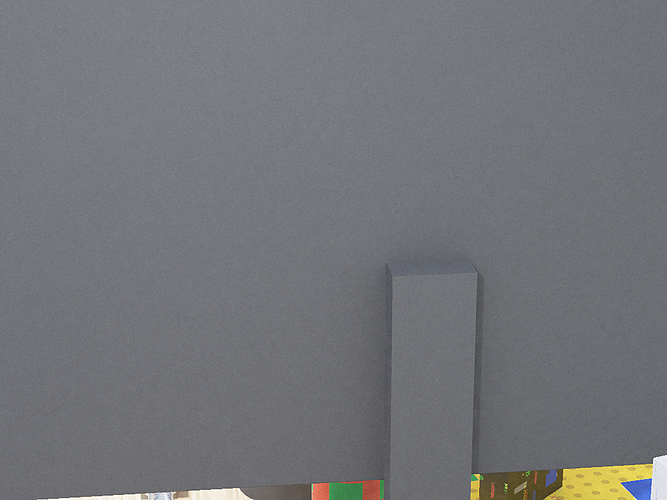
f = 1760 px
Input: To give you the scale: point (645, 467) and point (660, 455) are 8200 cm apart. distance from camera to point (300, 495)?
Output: 142.3 cm.
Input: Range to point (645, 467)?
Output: 149.4 cm.
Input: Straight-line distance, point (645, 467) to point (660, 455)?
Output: That 8200 cm doesn't fit this picture. I'd estimate 27.5 cm.
